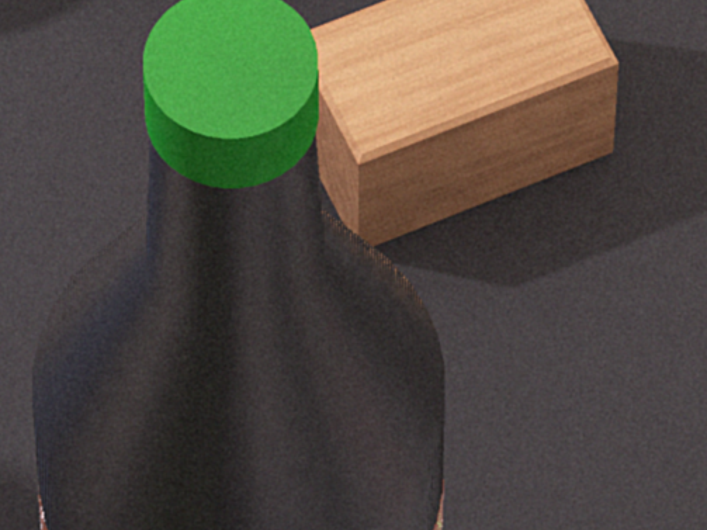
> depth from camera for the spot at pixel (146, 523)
~4.5 feet.
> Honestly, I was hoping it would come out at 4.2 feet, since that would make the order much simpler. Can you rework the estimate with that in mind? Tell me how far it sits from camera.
~4.5 feet.
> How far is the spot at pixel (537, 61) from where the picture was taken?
~5.2 feet.
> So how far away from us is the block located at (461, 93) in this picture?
~5.2 feet.
